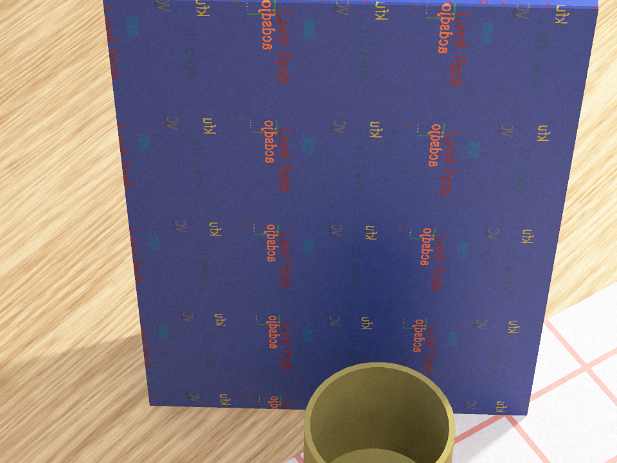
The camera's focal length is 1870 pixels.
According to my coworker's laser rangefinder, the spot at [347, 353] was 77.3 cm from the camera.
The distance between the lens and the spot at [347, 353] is 77.3 cm.
